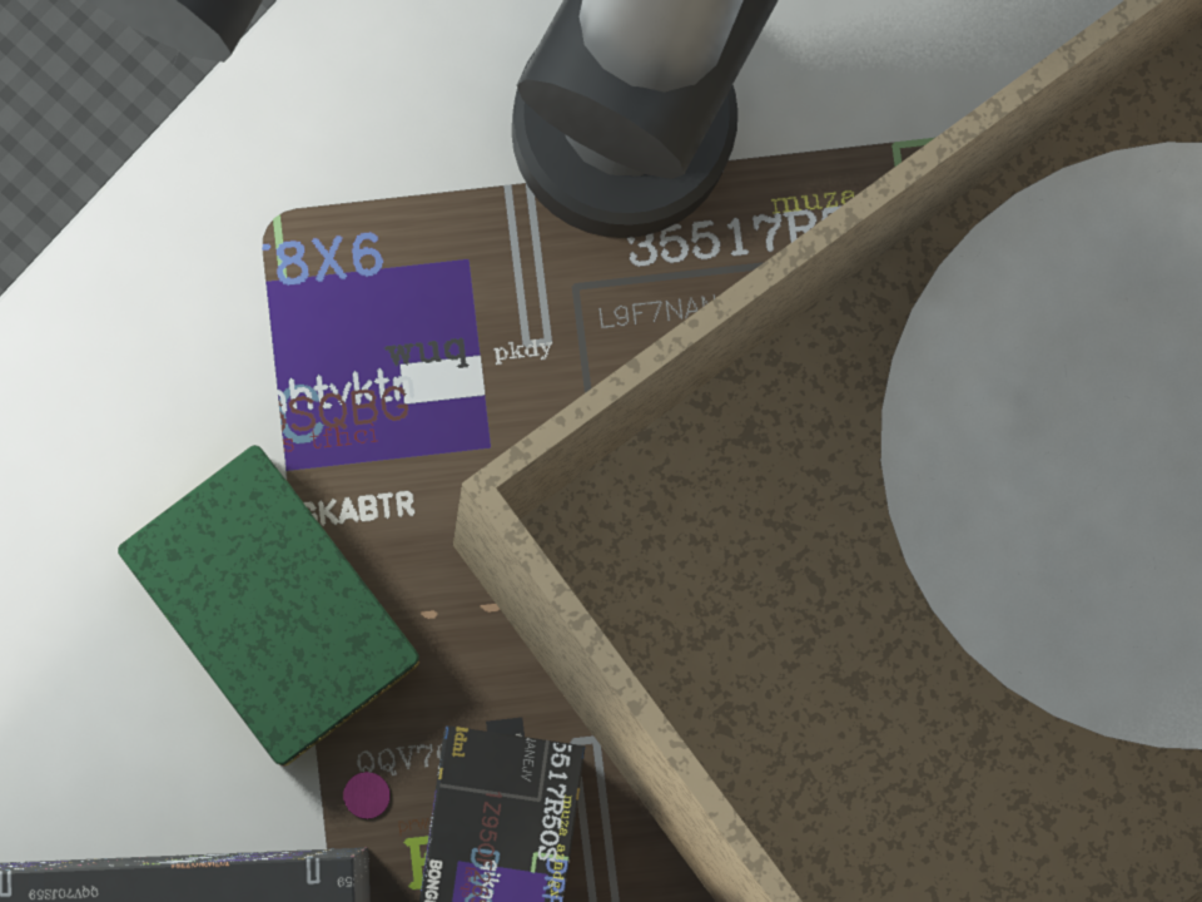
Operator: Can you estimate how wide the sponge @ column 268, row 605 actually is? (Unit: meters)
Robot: 0.072
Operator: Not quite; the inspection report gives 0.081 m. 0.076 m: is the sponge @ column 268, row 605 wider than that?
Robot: yes
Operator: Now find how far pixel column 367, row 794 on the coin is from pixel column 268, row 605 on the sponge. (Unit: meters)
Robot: 0.101
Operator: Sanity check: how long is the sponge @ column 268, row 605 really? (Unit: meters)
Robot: 0.126
